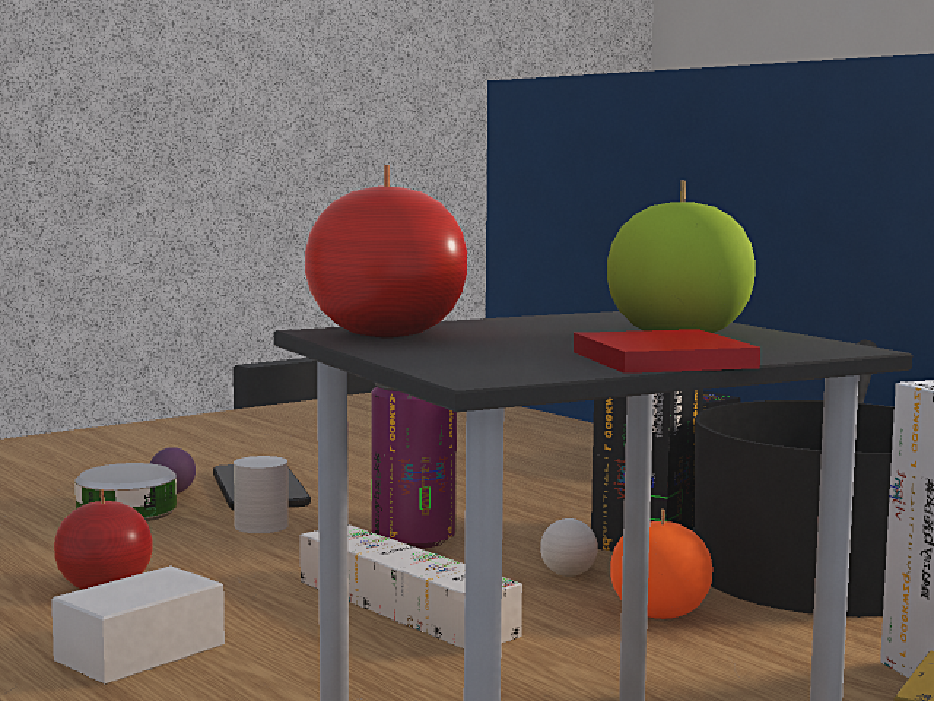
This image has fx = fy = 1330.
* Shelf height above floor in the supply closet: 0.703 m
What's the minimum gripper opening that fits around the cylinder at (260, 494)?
Around 0.043 m.
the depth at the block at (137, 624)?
Around 0.796 m.
